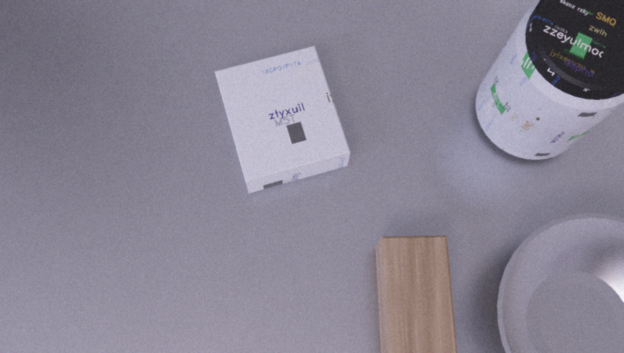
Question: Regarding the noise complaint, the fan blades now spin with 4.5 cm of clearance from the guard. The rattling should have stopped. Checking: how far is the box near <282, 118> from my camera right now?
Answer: 40.7 cm

